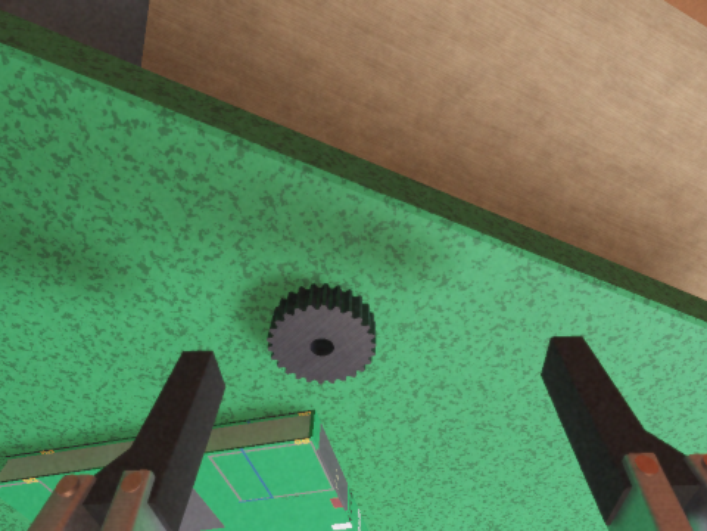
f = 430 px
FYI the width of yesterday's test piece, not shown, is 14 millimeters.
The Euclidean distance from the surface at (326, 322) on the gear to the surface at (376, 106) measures 912 millimeters.
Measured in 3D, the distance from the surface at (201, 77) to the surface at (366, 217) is 960 millimeters.
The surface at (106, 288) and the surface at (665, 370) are 241 millimeters apart.
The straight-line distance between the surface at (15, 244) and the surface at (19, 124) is 47 millimeters.
